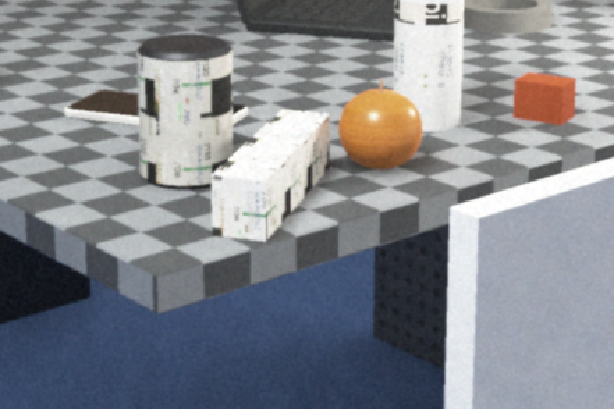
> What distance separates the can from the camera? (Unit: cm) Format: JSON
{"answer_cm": 123}
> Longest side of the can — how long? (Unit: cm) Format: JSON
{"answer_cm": 12}
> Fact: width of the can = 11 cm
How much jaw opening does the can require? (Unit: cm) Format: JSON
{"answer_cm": 11}
